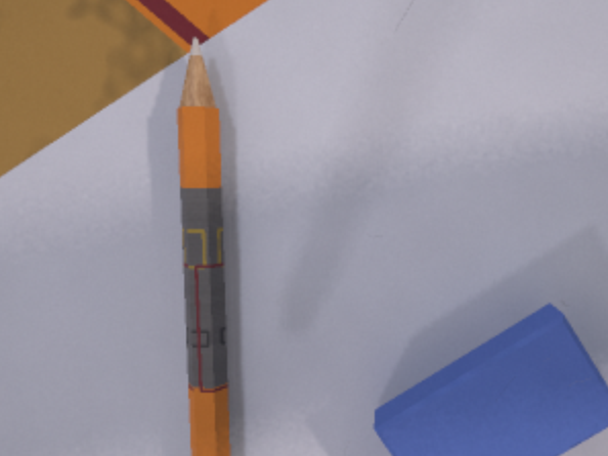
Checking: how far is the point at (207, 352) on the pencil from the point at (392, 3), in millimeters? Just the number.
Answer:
84
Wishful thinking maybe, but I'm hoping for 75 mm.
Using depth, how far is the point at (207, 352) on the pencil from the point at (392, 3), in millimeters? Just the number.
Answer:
84
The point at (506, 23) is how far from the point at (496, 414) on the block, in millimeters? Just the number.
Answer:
82
